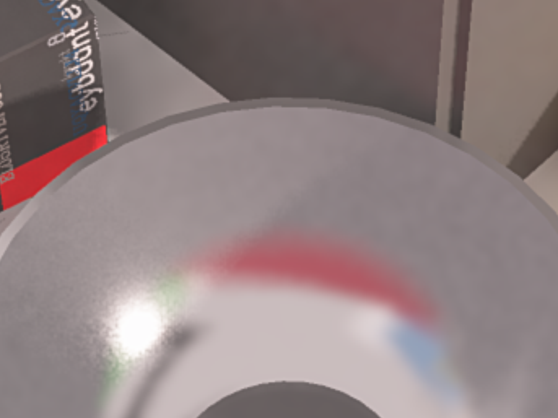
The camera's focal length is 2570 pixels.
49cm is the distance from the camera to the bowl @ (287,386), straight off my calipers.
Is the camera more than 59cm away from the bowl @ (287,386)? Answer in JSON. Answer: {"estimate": false}
